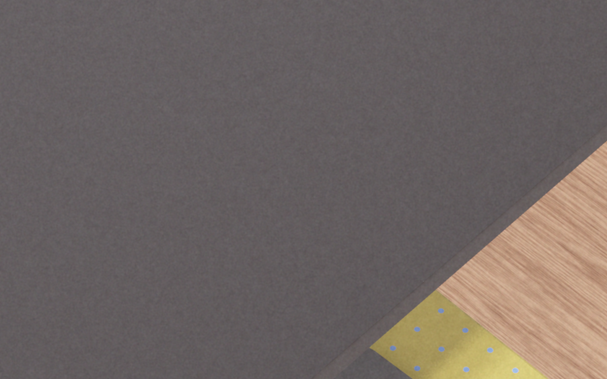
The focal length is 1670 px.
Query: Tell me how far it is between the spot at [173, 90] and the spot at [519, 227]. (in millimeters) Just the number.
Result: 1484
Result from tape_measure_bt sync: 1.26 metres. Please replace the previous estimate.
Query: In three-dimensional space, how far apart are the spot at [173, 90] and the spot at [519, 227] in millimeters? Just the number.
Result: 1260
